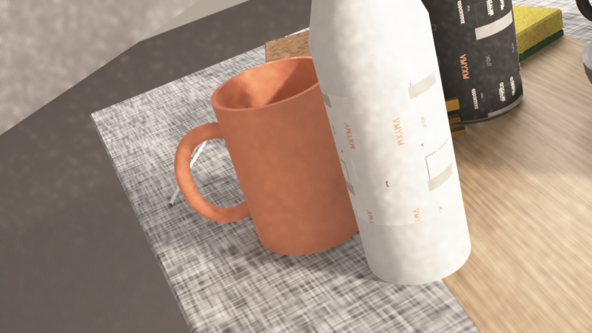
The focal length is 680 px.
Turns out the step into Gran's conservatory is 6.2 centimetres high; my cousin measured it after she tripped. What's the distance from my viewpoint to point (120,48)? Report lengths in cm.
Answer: 469.2cm
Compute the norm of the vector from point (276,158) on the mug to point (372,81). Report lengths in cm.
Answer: 9.7cm
